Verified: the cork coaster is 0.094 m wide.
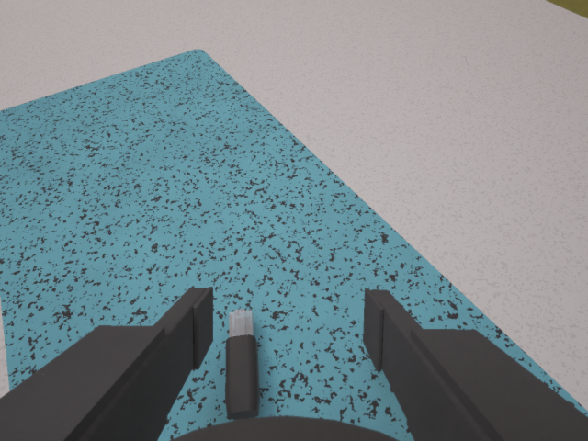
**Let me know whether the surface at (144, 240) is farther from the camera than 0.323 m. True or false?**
False

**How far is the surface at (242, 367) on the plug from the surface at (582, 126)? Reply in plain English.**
I'd say 0.312 m.

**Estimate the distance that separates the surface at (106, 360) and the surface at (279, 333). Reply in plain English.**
The distance is about 0.124 m.

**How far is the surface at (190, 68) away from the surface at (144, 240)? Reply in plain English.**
The distance is about 0.227 m.

